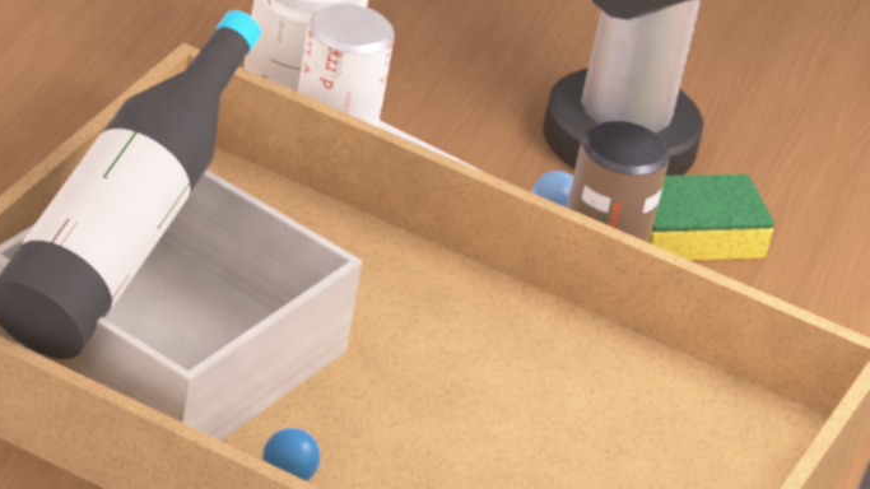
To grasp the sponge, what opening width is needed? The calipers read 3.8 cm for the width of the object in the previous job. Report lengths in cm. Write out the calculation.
Depth ≈ 252.5 cm
Endpoints: (655, 217), (771, 217)
Span in pixels = 771 - 655 = 116 px
Focal length ≈ 3280 px
True span = depth × span in pixels / focal length = 252.5 × 116 / 3280 = 8.9 cm
